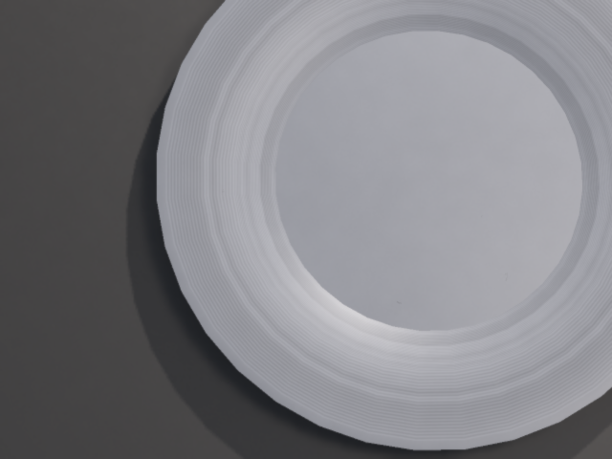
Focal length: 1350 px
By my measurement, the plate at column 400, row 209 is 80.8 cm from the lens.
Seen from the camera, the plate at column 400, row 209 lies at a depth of 80.8 cm.
